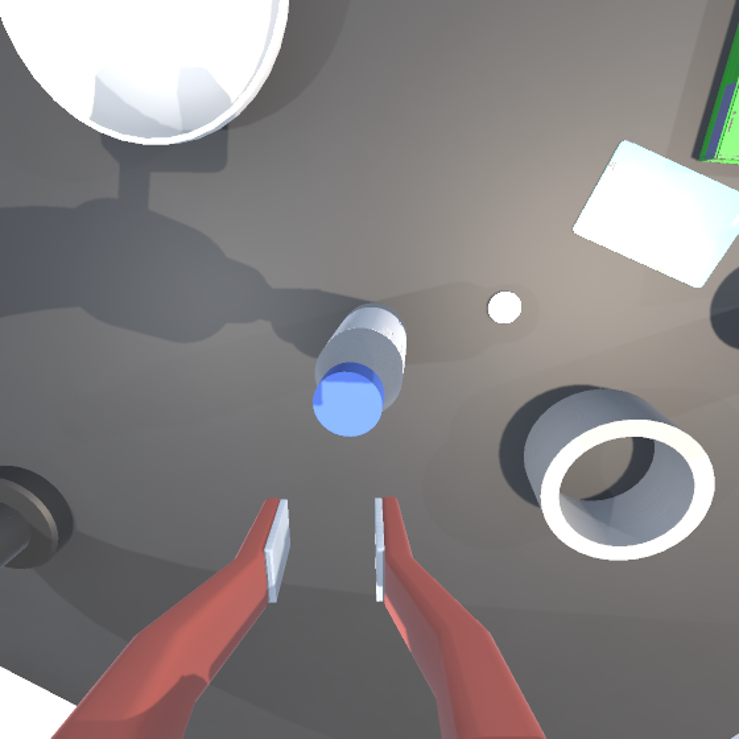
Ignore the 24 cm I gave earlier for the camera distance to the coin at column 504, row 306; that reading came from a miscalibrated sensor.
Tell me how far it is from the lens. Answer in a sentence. That's 28.8 cm.
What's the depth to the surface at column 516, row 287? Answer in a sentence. The depth is 28.6 cm.
